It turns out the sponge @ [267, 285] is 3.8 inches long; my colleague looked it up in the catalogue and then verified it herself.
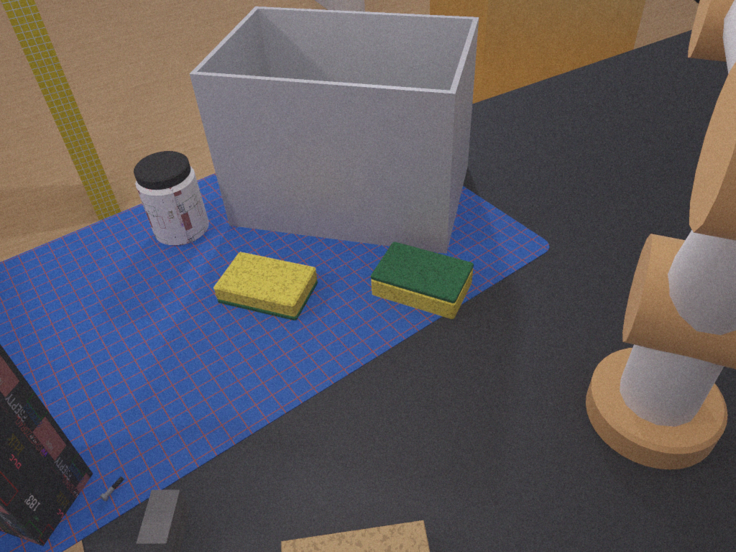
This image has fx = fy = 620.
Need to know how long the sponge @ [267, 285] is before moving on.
The answer is 3.8 inches.

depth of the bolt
That's 20 inches.

